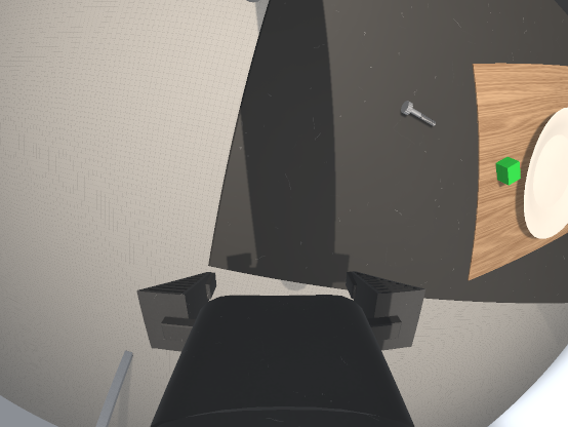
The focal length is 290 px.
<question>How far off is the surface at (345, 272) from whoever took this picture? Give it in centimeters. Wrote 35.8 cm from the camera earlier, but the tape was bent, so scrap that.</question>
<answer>35</answer>
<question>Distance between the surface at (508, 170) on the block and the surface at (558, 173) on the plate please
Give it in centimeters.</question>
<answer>16.7</answer>
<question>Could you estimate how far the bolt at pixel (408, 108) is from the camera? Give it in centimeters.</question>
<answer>25.9</answer>
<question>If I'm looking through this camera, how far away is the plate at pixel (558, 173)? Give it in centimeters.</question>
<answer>31.3</answer>
